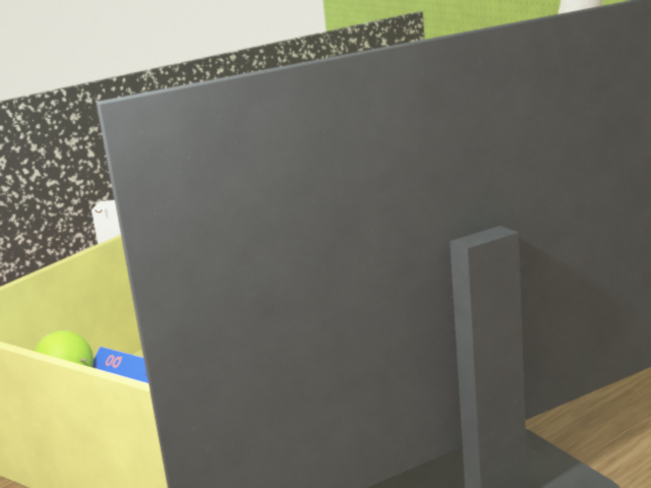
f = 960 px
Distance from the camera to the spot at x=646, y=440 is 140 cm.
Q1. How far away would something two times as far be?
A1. It works out to 280 cm.

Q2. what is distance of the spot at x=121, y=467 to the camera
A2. Depth: 128.3 cm.

